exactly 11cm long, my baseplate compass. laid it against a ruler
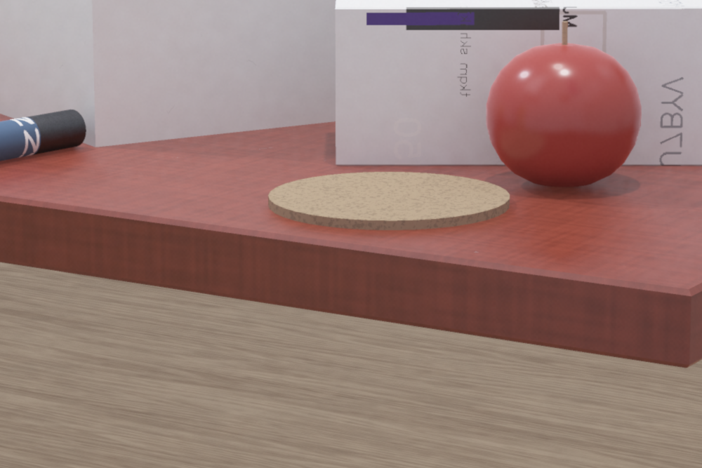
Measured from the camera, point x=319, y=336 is 425.6cm away.
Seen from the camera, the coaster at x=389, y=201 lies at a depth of 102.1cm.
